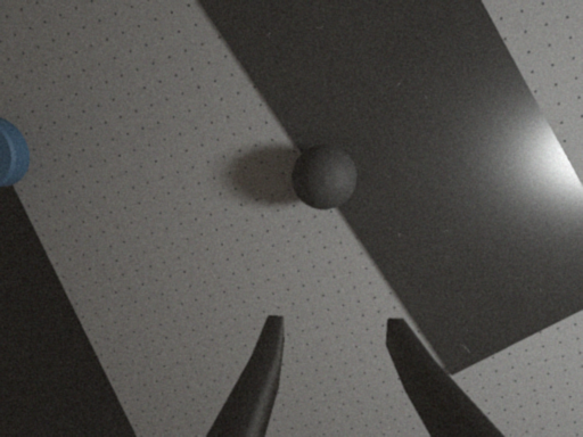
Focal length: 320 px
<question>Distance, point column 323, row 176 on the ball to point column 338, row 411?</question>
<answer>13.9 in</answer>
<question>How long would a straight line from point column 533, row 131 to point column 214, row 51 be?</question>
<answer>Just about 14.8 in.</answer>
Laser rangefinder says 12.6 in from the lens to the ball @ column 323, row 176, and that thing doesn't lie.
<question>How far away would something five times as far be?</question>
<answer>That comes to 63 in.</answer>
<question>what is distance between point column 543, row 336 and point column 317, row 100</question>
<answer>16.5 in</answer>
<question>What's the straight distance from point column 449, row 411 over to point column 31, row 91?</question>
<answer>I get 20.6 in.</answer>
